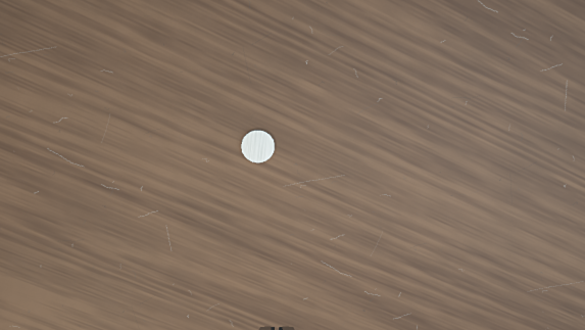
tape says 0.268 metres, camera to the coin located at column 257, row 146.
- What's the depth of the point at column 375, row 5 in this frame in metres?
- 0.253 metres.
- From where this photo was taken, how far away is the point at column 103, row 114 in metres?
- 0.259 metres.
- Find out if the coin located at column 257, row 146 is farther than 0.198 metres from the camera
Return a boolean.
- True
